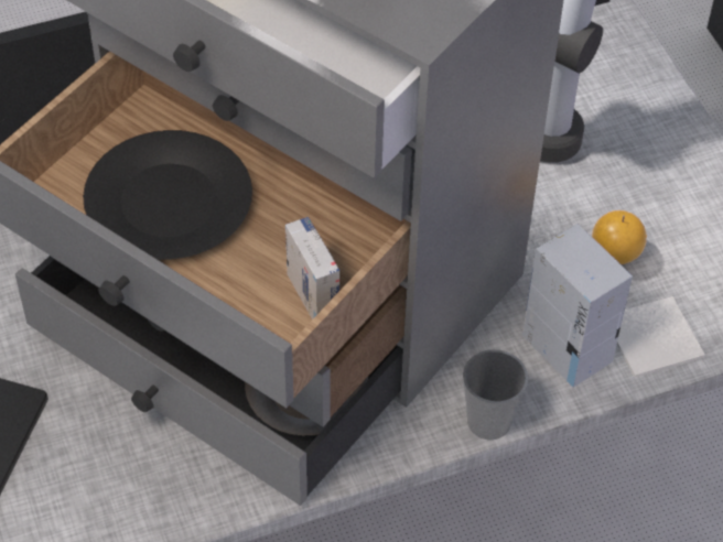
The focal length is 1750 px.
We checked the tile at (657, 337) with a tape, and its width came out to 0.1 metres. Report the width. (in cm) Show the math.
Actual size: about 10.0 cm (as stated)
There's nothing to calculate: the width is 10.0 cm.
